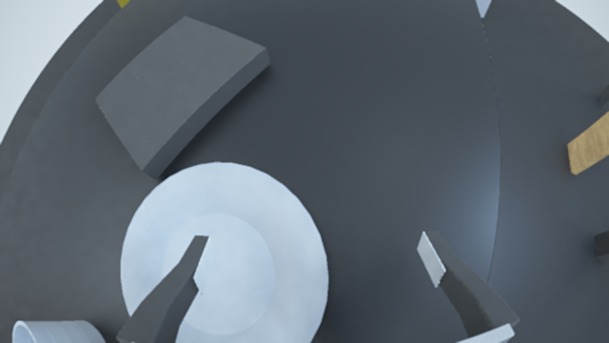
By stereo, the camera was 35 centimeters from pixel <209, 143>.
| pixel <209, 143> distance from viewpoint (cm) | 35 |
